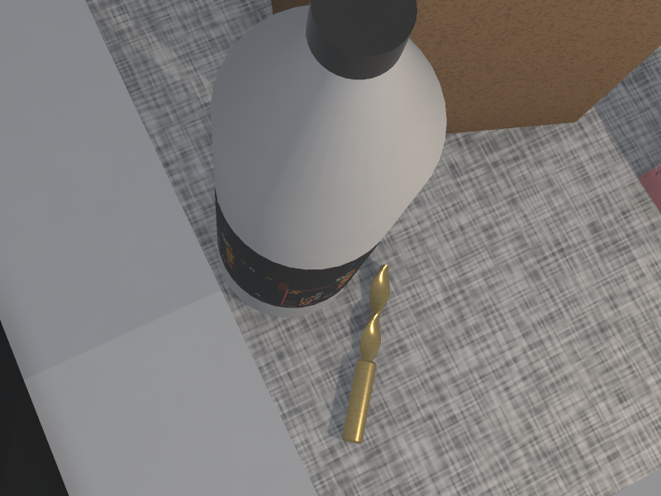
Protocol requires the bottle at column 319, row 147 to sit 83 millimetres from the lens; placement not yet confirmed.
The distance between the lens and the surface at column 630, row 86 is 587 millimetres.
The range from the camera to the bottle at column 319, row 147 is 268 millimetres.
